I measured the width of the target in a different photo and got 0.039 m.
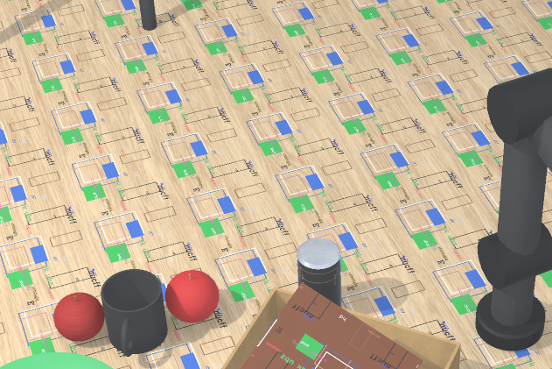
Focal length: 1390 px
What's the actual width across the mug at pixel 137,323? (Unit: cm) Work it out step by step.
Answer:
Depth ≈ 206.0 cm
Opposite edges: (105, 317), (164, 306)
Apparent size = sqrt((164 - 105)^2 + (317 - 306)^2) = 60 px
Real size = depth * apparent size / focal length = 206.0 * 60 / 1390 = 8.9 cm
